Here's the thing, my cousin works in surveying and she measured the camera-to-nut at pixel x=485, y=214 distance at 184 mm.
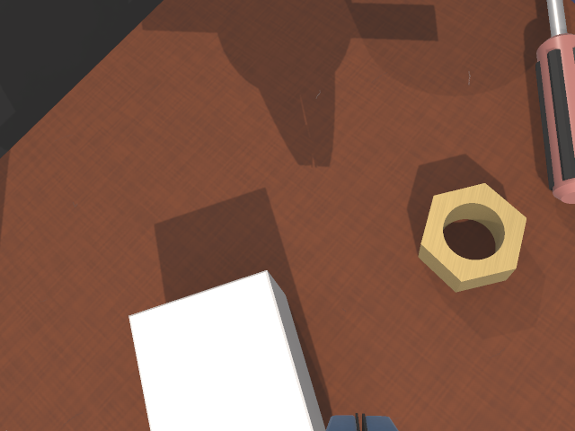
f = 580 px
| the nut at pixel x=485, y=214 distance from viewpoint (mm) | 184 |
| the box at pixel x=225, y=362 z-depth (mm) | 155 |
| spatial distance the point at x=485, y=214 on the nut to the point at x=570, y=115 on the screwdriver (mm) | 42 |
